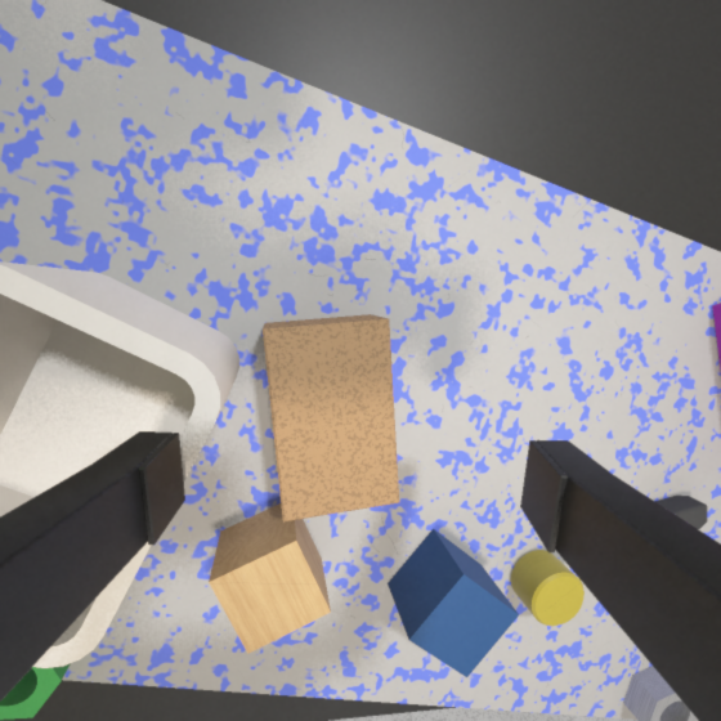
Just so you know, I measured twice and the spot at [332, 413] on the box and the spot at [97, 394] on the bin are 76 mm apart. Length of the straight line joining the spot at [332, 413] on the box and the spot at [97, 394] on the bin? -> 76 mm
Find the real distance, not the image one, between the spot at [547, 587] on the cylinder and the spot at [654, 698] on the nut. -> ~91 mm
